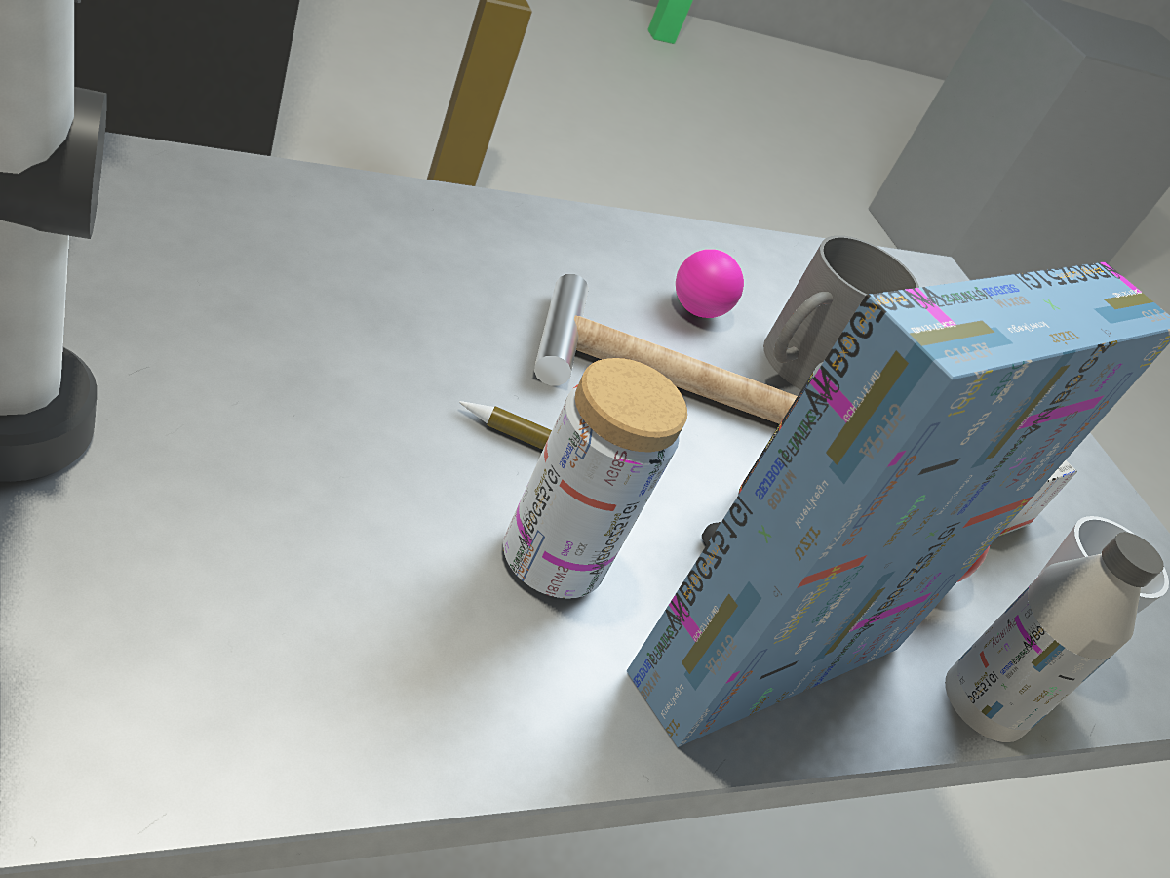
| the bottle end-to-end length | 16 centimetres |
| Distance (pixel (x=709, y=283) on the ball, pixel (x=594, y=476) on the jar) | 35.5 centimetres |
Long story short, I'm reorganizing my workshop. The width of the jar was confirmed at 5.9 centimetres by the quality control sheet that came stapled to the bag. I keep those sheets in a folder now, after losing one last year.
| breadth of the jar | 5.9 centimetres |
